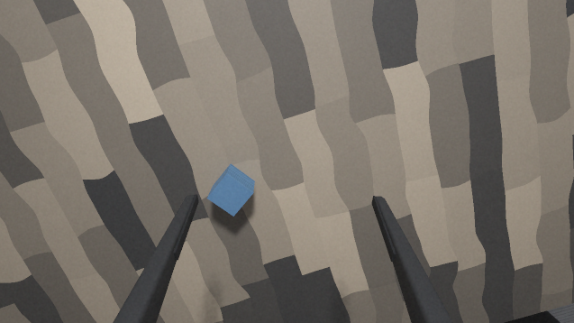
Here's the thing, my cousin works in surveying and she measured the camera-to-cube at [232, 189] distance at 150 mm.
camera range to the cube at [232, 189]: 150 mm
